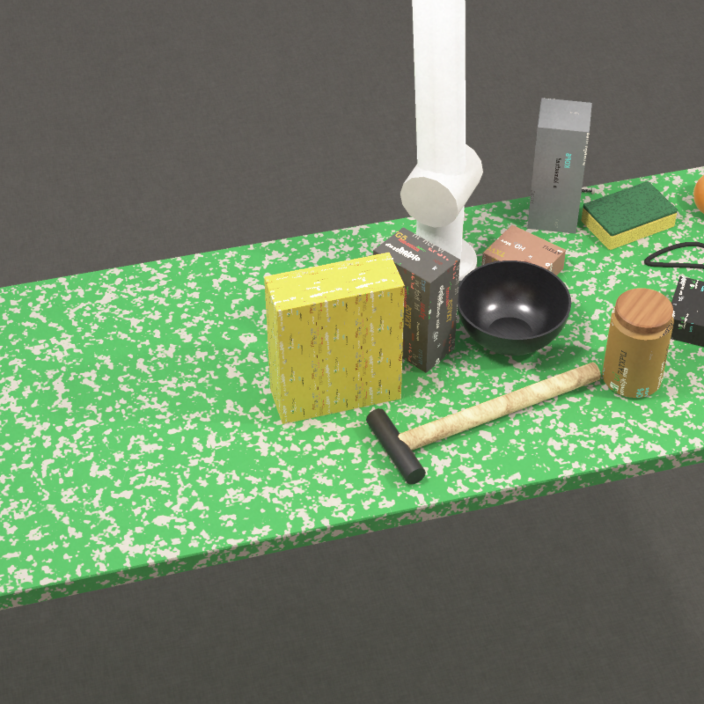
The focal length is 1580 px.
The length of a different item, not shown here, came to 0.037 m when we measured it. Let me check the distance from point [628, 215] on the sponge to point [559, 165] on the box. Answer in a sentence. The distance is about 0.14 m.
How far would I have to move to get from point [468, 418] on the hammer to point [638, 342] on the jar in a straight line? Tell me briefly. Around 0.23 m, point to point.
